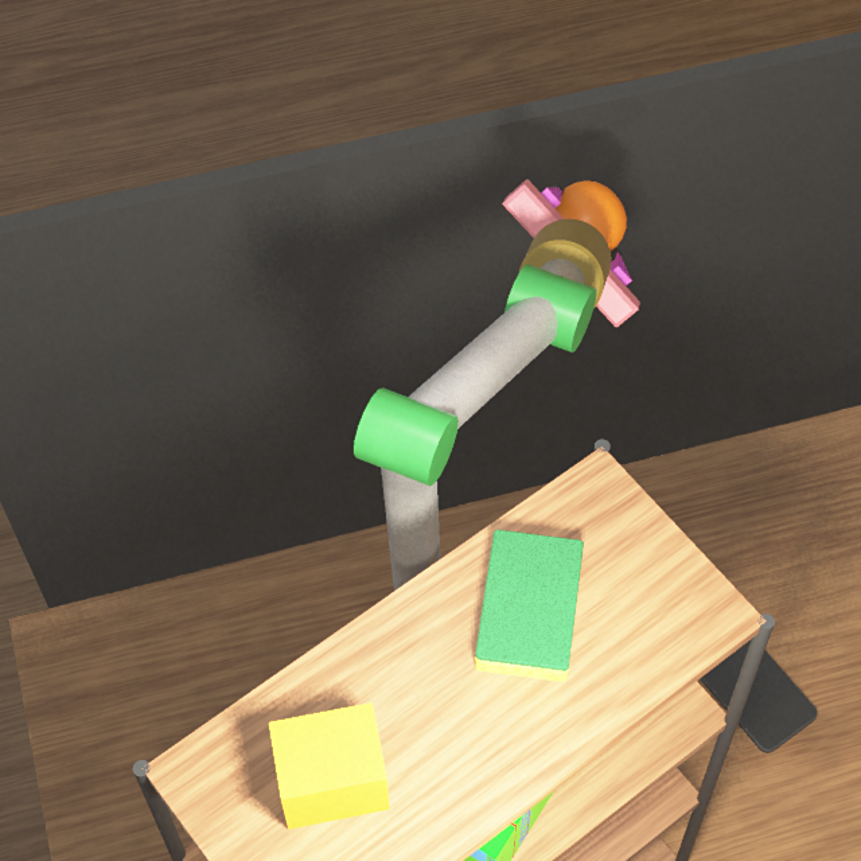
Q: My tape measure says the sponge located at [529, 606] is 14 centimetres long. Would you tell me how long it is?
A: 14 centimetres
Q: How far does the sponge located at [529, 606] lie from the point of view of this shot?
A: roughly 175.4 centimetres
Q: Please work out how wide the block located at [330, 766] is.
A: roughly 9.1 centimetres
